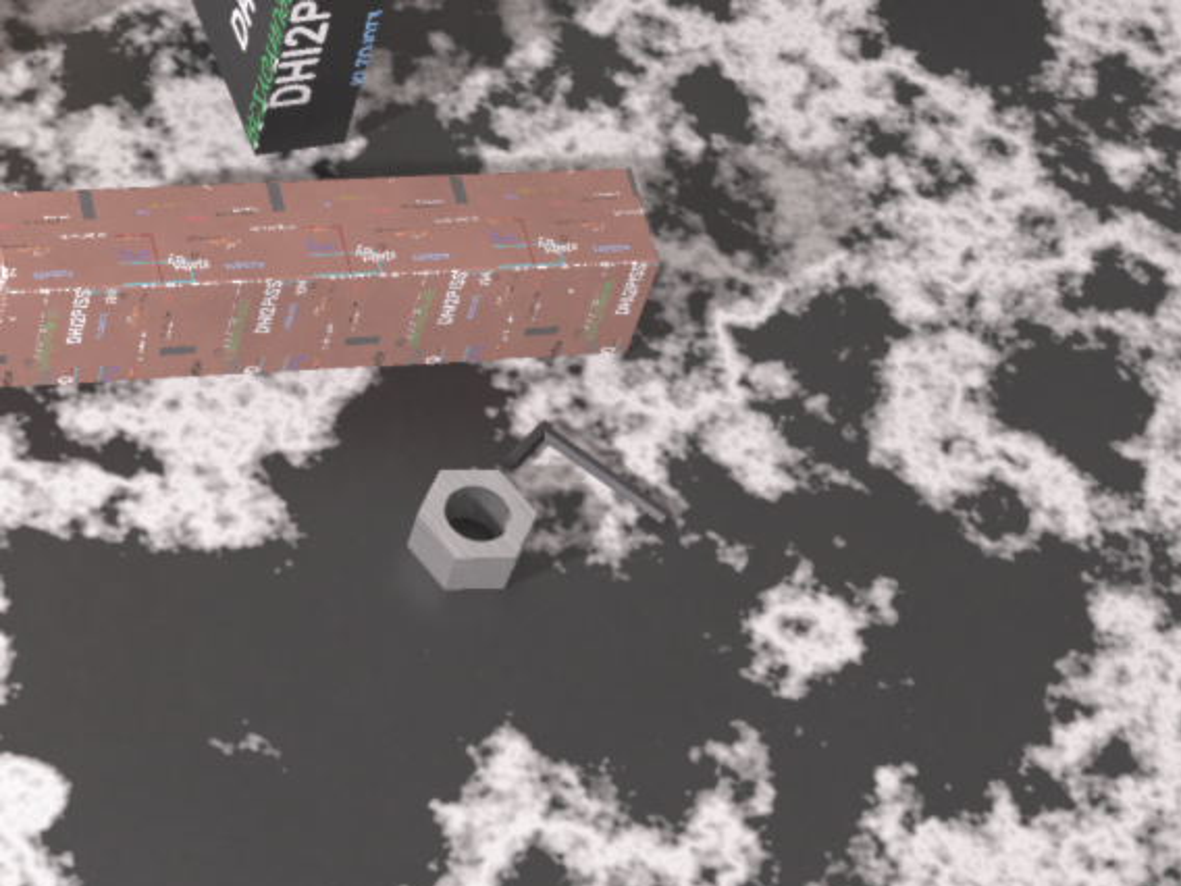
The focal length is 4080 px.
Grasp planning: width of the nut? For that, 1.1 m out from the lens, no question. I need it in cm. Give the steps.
Depth = 110.0 cm (as stated)
Edges: (423, 507), (521, 552)
Span in the image = √((521 - 423)² + (552 - 507)²) = 108 px
True span = depth · span in the image / focal length = 110.0 · 108 / 4080 = 2.9 cm
